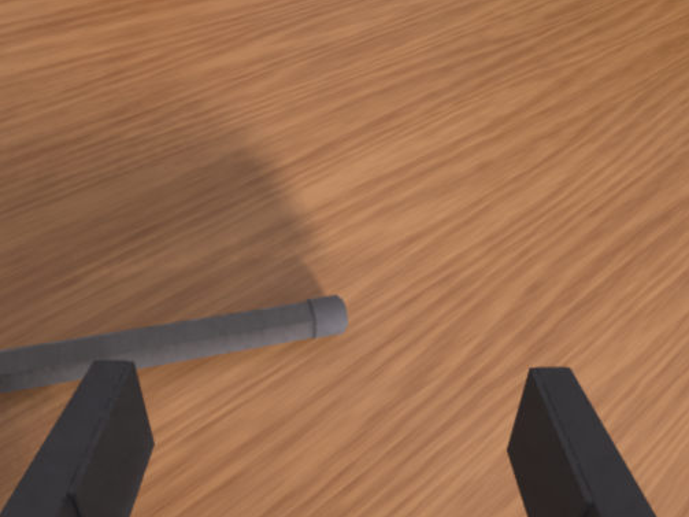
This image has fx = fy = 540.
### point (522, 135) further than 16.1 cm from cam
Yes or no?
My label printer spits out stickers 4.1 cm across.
Yes.

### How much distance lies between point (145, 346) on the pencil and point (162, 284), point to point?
2.4 cm.

